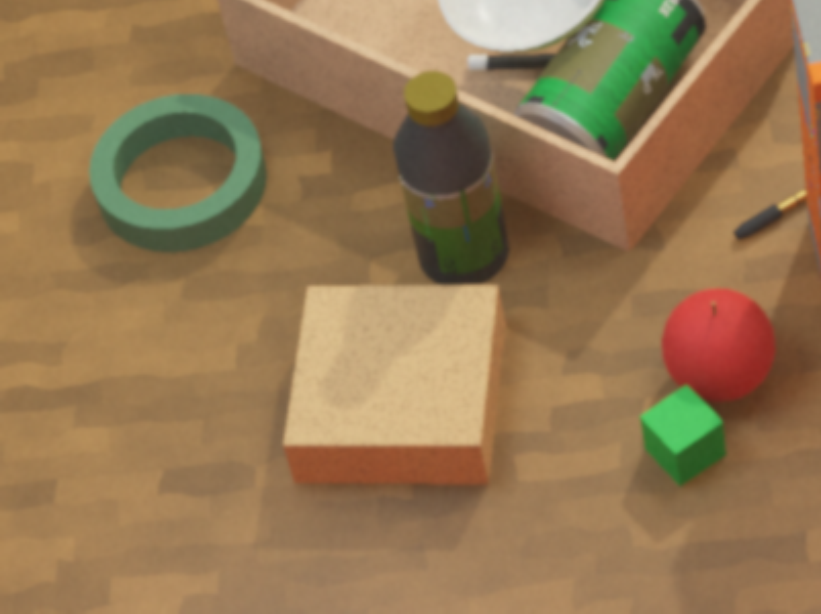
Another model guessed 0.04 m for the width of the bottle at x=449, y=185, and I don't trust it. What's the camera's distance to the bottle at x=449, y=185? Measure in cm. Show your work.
Physical size ≈ 5.4 cm
Edges: (401, 188), (493, 170)
Size in pixels = √((493 - 401)² + (188 - 170)²) = 94 px
Focal length ≈ 3430 px
Depth = focal length × physical size / size in pixels = 3430 × 5.4 / 94 = 197.0 cm
